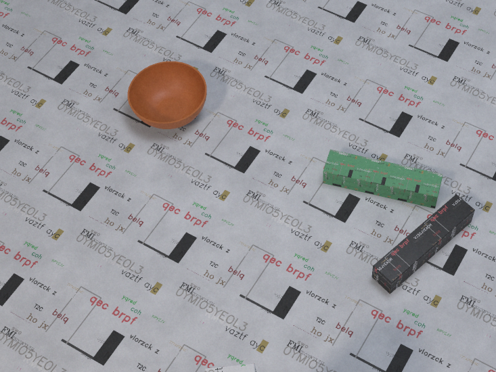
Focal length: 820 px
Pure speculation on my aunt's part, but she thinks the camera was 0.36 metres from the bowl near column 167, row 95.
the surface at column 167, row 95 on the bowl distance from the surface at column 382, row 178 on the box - 0.43 metres
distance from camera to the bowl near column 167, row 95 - 1.48 metres
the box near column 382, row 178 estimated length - 0.19 metres
